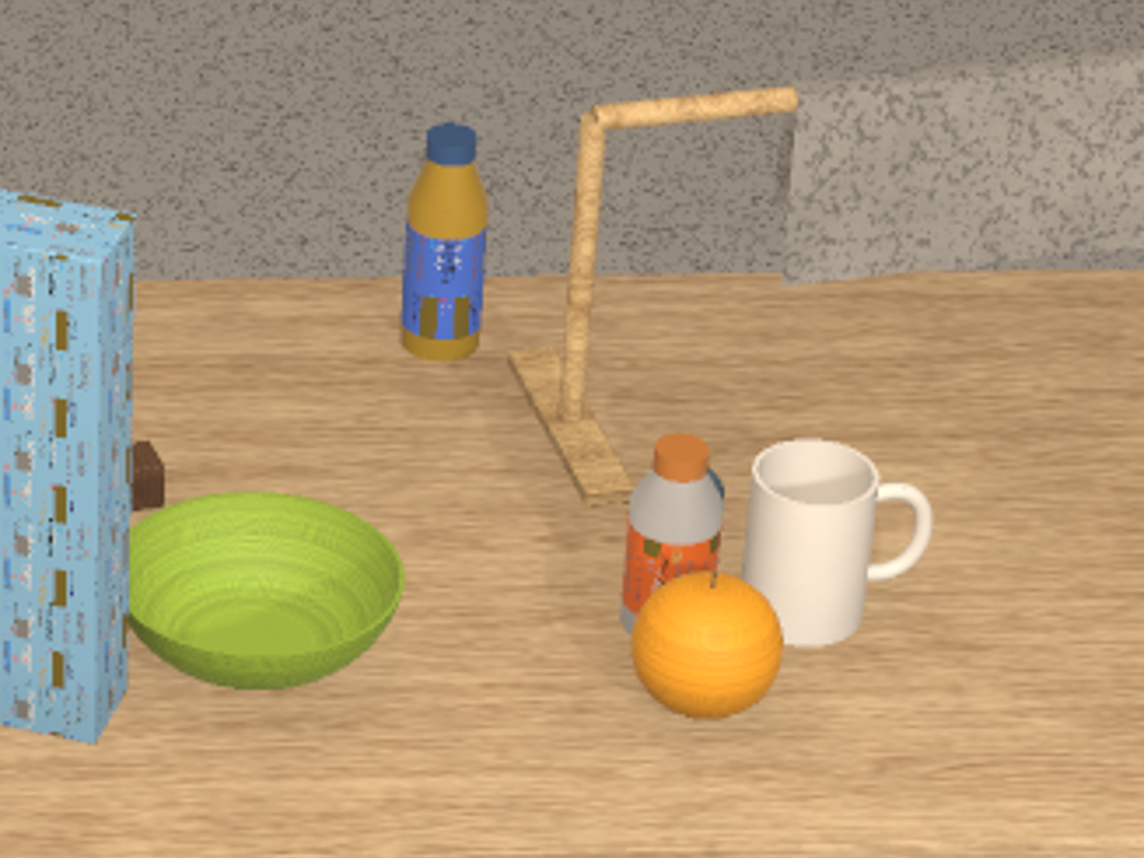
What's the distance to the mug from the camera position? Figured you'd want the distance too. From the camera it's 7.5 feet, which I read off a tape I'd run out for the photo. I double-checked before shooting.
The camera is separated from the mug by 7.5 feet.
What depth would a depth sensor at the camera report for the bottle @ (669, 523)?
In camera coordinates, the bottle @ (669, 523) has a depth of 7.5 feet.
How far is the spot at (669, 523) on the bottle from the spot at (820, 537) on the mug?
The straight-line distance between the spot at (669, 523) on the bottle and the spot at (820, 537) on the mug is 0.2 feet.
